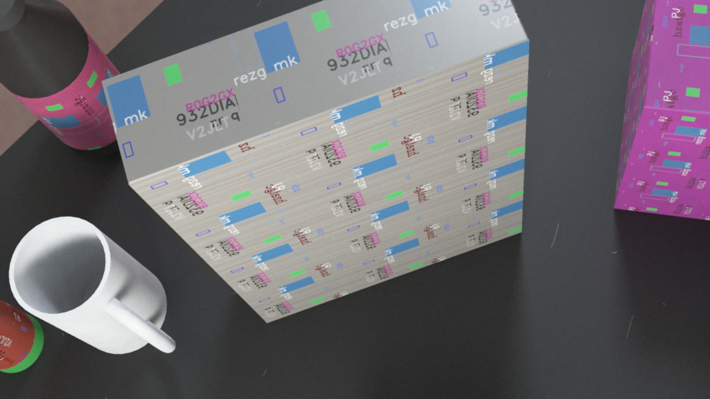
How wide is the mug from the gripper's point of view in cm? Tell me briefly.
It measures about 6.5 cm.

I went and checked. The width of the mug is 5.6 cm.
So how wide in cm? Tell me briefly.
5.6 cm

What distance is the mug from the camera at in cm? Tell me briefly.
The camera is 61.9 cm from the mug.

